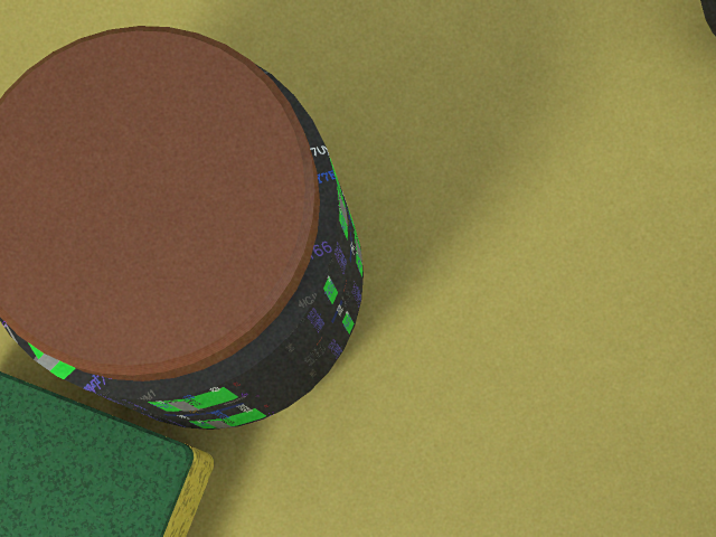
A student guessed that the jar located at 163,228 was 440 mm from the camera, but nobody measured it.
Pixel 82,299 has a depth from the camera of 321 mm.
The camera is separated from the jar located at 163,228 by 323 mm.
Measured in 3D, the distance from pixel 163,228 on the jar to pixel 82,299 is 24 mm.
